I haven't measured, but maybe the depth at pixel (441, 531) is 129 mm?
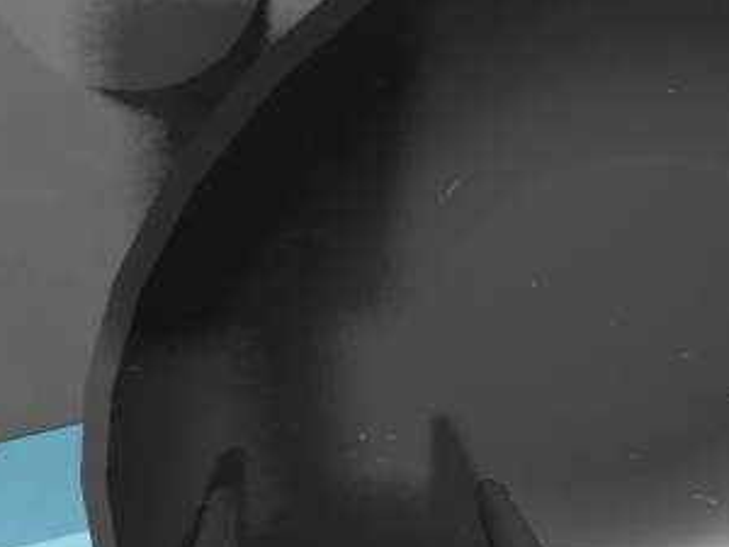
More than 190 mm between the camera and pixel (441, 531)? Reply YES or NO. NO
